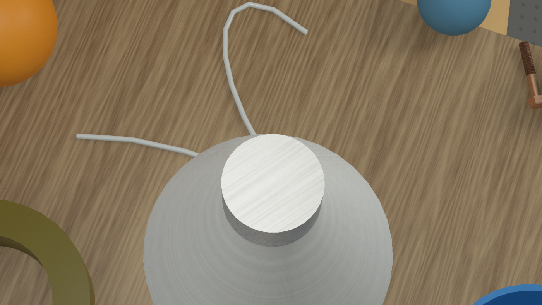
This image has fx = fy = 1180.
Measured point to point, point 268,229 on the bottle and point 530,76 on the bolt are 38.5 centimetres apart.
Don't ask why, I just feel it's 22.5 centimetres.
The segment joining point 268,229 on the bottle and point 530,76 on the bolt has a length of 38.5 centimetres.
